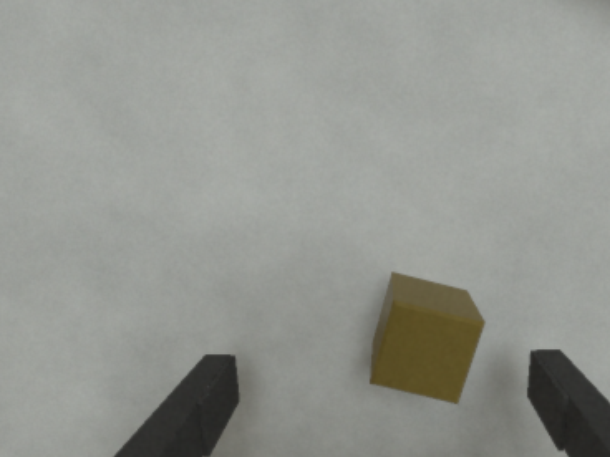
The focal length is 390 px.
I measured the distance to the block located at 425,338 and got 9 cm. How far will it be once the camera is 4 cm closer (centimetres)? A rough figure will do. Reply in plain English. That would be 5 cm.
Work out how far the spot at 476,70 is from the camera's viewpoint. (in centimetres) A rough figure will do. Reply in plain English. The range from the camera to the spot at 476,70 is 10 cm.
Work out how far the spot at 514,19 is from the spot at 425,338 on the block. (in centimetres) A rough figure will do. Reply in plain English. The Euclidean distance from the spot at 425,338 on the block to the spot at 514,19 measures 8 cm.
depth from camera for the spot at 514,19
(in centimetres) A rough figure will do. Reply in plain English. The distance from the camera to the spot at 514,19 is 9 cm.
